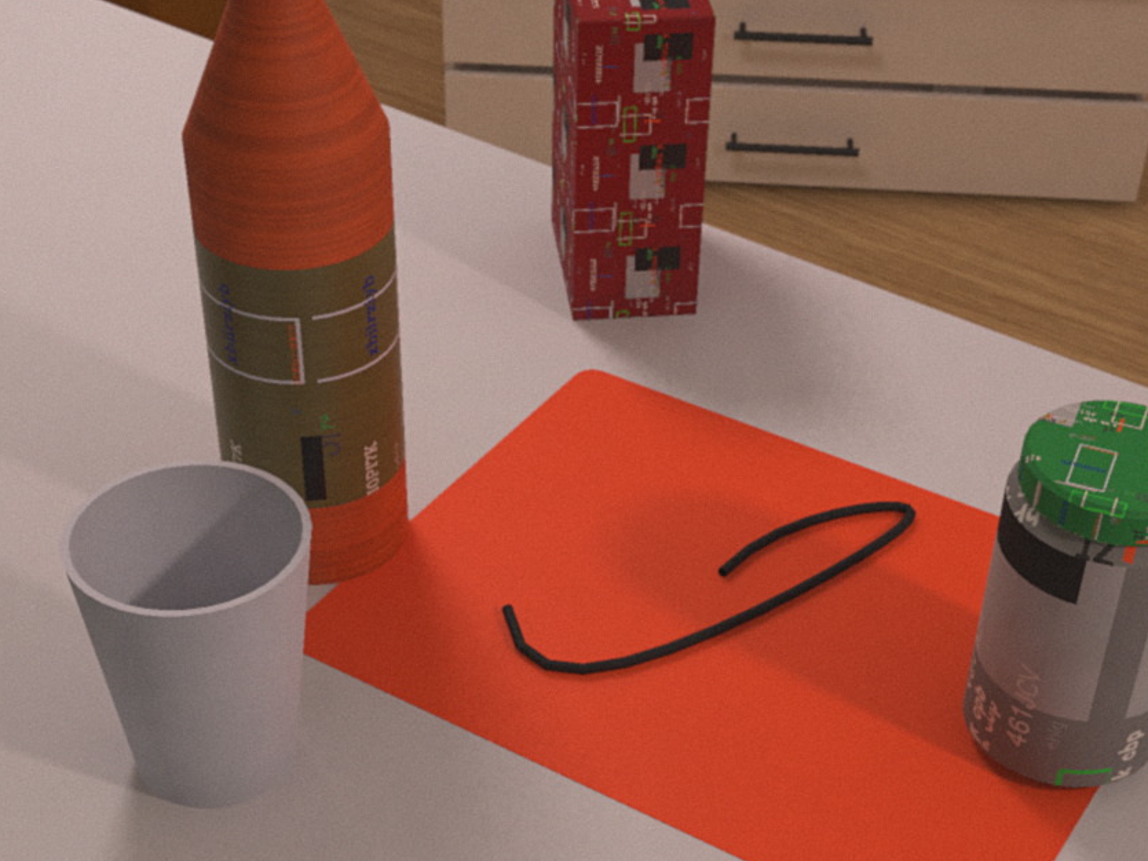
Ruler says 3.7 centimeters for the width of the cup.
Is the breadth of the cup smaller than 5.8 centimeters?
Yes

